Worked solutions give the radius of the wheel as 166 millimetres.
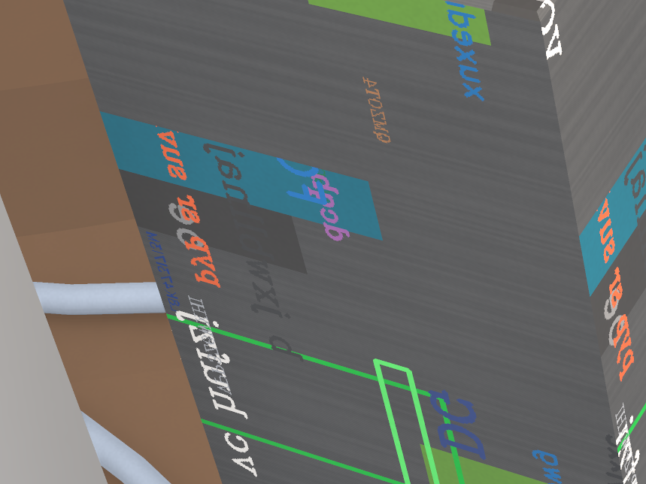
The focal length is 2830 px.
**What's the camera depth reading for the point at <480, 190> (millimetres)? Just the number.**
367

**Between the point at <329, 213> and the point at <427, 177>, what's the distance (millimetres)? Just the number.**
22

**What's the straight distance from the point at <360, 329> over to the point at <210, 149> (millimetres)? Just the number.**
35

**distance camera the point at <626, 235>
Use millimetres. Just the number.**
377

